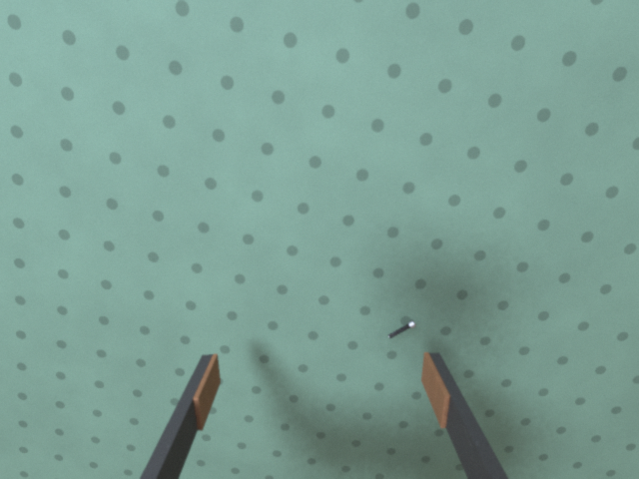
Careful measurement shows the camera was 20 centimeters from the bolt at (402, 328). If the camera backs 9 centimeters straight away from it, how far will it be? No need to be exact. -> 29 centimeters
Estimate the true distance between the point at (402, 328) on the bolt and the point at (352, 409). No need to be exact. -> ~7 centimeters
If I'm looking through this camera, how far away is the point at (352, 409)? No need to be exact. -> ~22 centimeters
